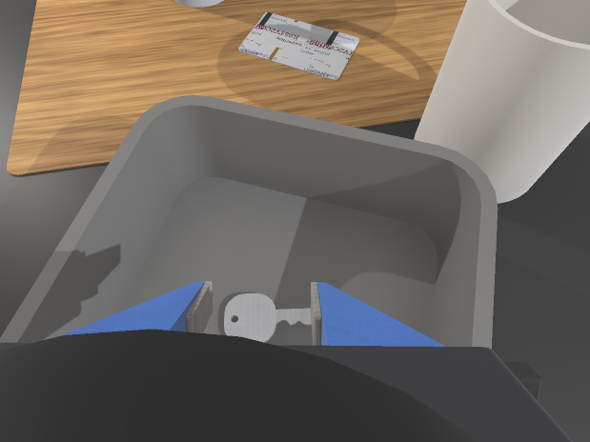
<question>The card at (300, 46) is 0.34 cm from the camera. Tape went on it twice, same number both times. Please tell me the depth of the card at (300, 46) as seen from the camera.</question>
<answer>Roughly 0.337 m. The 0.34 cm figure must have the wrong number or unit.</answer>
